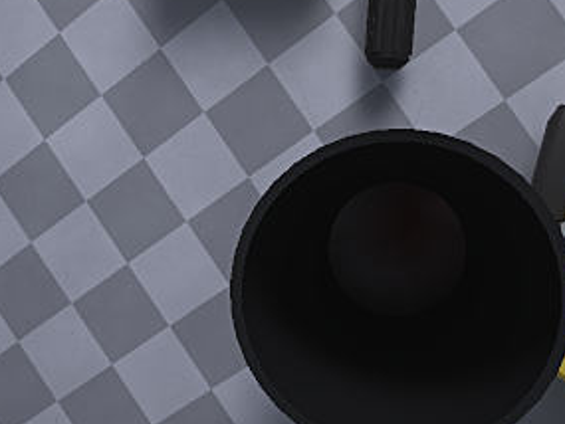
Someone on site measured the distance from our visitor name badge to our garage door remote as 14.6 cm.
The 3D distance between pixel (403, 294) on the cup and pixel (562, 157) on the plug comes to 7.5 cm.
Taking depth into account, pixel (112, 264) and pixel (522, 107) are 17.4 cm apart.
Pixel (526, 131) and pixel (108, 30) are 17 cm apart.
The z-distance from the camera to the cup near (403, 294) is 28.5 cm.
